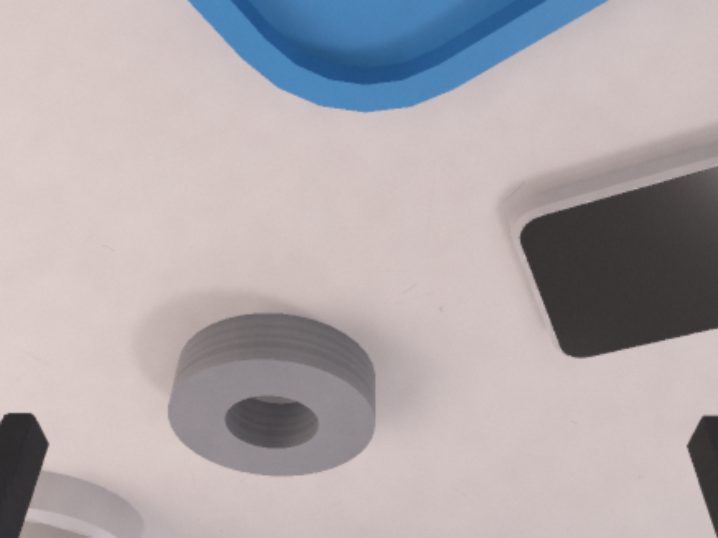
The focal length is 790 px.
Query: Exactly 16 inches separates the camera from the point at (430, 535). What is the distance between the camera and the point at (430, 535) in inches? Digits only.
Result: 16
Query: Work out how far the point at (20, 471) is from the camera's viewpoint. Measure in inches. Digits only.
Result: 5.4
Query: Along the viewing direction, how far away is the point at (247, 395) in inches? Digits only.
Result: 11.2
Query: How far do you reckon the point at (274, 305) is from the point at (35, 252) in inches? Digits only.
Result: 3.2
